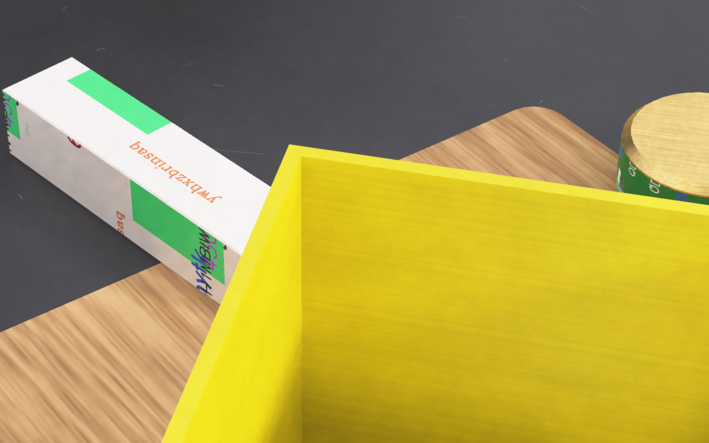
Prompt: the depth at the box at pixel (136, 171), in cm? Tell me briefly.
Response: Looks like 85.3cm.

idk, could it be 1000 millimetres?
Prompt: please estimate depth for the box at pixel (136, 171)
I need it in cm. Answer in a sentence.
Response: That's 85.3cm.

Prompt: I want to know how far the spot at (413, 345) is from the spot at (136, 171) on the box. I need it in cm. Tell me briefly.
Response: Estimated: 21.8cm.

